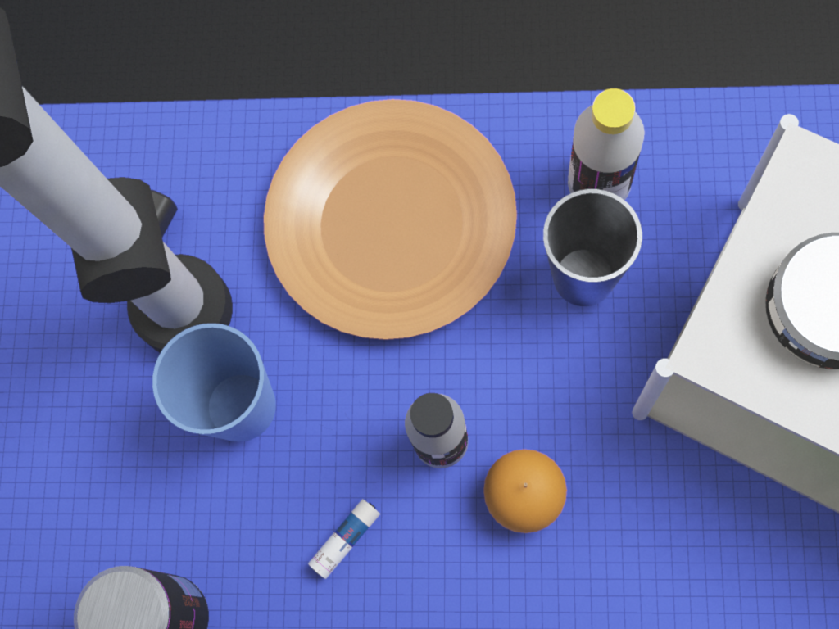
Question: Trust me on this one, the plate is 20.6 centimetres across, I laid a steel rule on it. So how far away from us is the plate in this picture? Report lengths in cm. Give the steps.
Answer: Actual size = 20.6 cm (as stated)
Opposite edges: (302, 306), (477, 131)
Size in the image = √((477 - 302)² + (306 - 131)²) = 247 px
Focal length ≈ 1200 px
Distance from the camera = focal length × actual size / size in the image = 1200 × 20.6 / 247 = 100.1 cm
